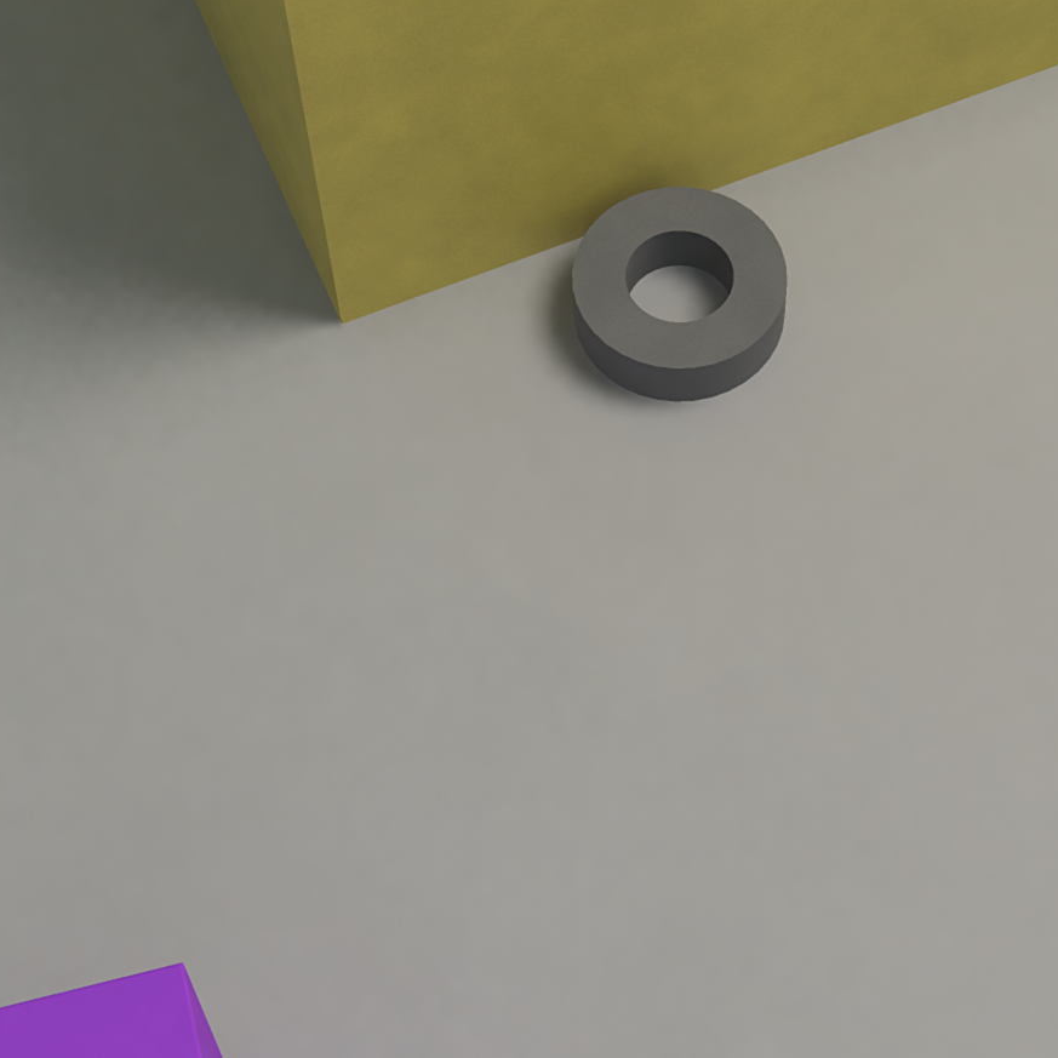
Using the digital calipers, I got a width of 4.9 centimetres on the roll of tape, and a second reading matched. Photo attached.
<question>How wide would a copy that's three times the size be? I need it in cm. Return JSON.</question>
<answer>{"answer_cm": 14.7}</answer>
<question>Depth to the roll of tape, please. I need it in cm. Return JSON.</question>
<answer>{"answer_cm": 70.2}</answer>
